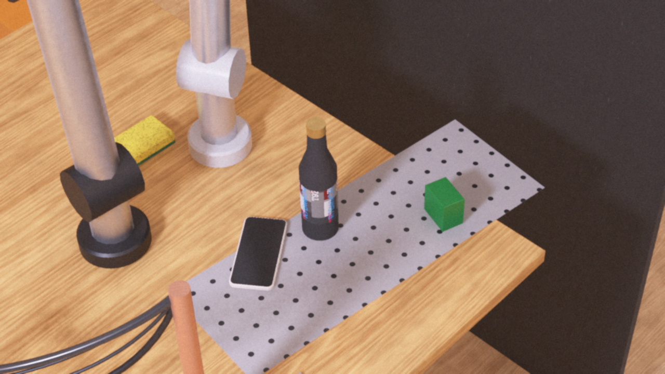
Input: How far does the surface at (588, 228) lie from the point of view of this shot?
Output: 2.5 m
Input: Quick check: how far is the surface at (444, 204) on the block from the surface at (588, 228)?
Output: 0.59 m
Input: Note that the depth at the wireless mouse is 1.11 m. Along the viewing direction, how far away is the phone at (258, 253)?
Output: 2.02 m
